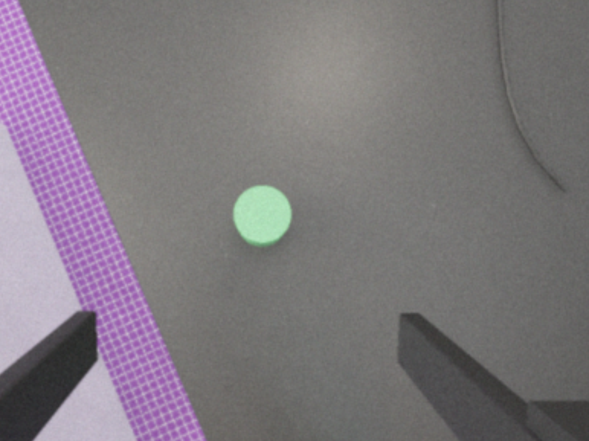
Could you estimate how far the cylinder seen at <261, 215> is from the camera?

43.4 cm

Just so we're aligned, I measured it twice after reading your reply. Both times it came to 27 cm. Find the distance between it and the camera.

27 cm

